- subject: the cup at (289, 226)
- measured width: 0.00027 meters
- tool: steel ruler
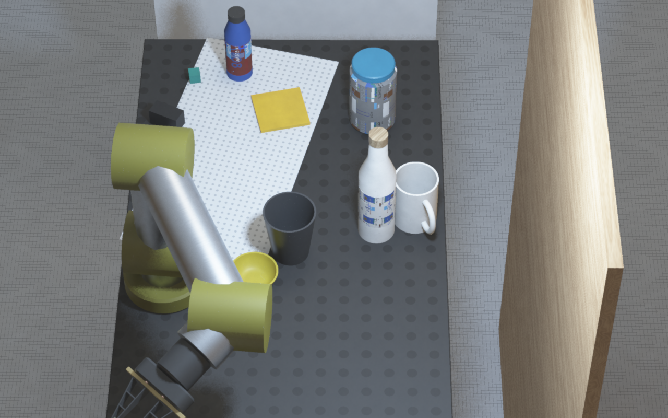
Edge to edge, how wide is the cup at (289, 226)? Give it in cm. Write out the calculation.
0.00027 meters can't be right, so I'll go by the picture.
Distance from the camera ≈ 302.2 cm
Opposite edges: (265, 223), (312, 232)
Apparent size = √((312 - 265)² + (232 - 223)²) = 48 px
Focal length ≈ 1910 px
True size = distance from the camera · apparent size / focal length = 302.2 · 48 / 1910 = 7.6 cm
